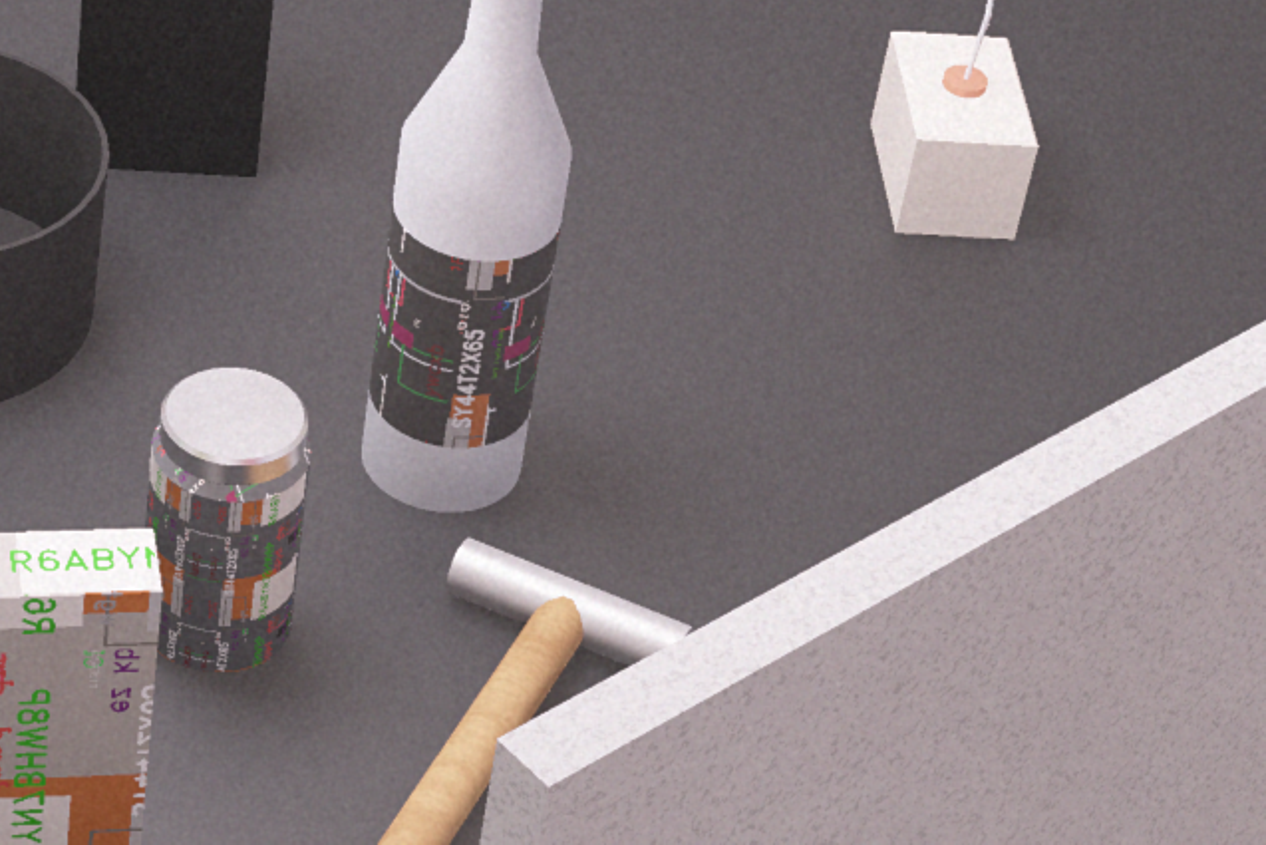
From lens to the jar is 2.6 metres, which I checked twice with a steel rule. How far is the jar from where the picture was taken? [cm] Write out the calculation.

Distance = 260.0 cm (given)
Answer: 260.0 cm
